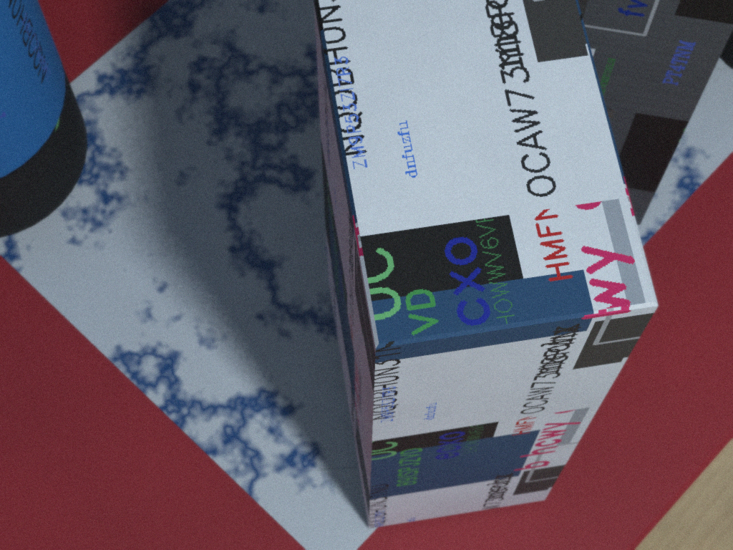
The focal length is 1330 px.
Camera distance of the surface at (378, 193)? 294 mm.
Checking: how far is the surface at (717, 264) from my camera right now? 494 mm.
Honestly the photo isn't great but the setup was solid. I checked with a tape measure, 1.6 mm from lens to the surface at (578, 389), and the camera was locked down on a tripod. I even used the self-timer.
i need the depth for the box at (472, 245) 289 mm.
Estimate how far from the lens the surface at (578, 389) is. I think there's been a mix-up: it looks like 335 mm, not 1.6 mm.
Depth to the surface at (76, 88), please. 519 mm.
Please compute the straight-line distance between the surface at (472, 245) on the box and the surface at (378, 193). 24 mm.
